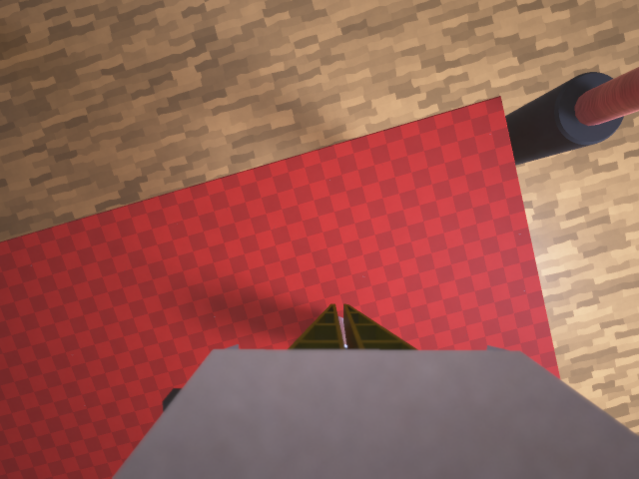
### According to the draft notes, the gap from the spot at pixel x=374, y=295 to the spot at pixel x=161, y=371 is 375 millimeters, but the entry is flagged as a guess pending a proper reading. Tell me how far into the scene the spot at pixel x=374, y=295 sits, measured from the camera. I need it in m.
About 0.365 m

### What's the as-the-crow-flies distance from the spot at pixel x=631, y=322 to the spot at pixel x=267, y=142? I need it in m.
About 1.744 m

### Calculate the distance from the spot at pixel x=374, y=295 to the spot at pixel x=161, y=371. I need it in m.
About 0.341 m

